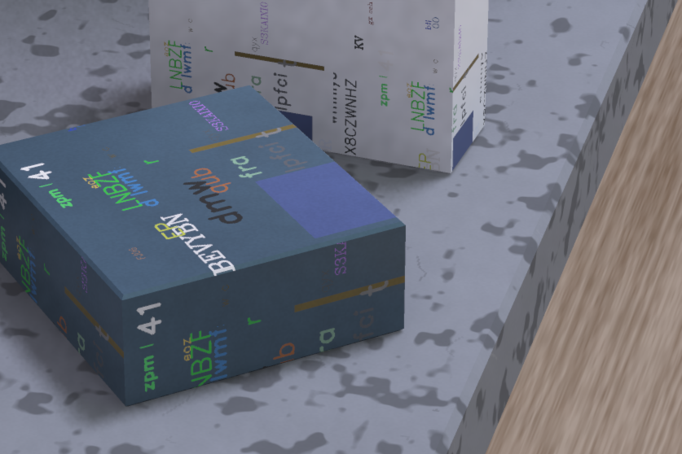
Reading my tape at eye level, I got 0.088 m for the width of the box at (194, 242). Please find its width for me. 0.088 m
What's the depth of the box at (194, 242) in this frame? around 0.716 m
